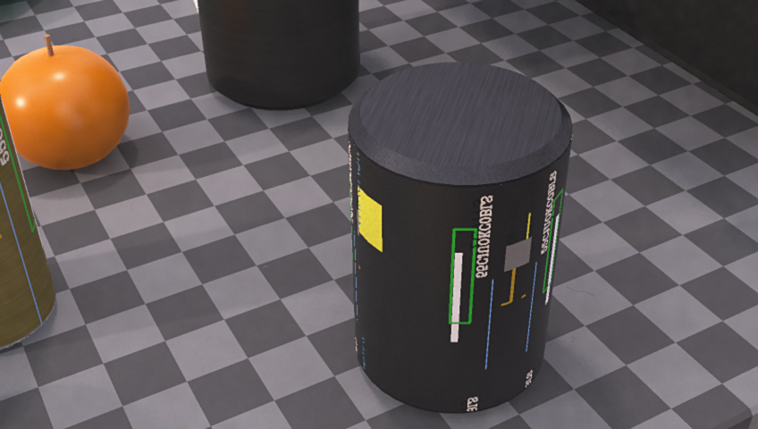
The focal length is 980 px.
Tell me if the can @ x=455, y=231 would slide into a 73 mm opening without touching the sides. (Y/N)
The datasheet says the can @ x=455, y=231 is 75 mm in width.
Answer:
N.
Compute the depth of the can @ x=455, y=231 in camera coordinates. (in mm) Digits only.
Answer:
325
